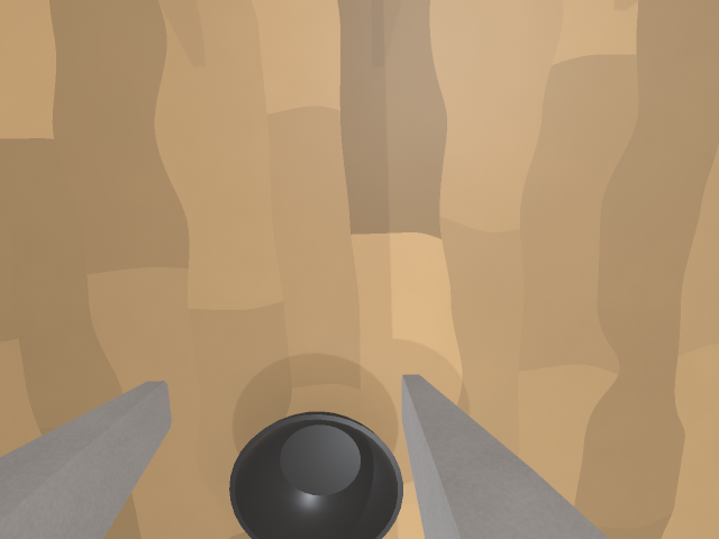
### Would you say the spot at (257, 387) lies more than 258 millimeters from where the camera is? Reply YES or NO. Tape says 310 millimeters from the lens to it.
YES

